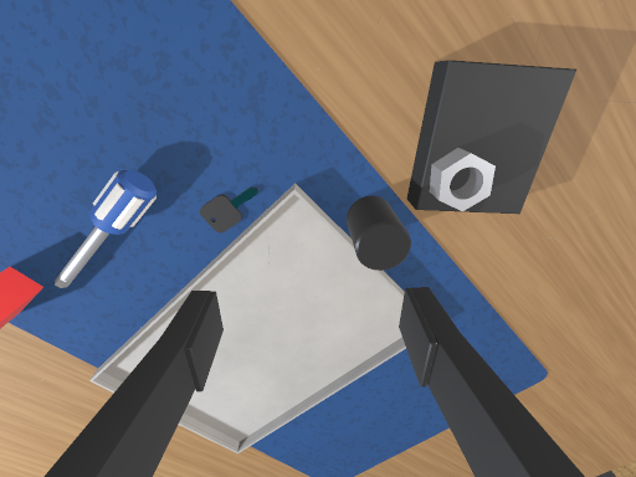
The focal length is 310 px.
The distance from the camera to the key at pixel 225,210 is 227 mm.
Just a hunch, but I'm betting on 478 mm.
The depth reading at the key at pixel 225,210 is 227 mm.
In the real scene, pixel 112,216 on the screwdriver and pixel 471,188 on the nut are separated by 235 mm, point to point.
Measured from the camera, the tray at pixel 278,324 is 281 mm away.
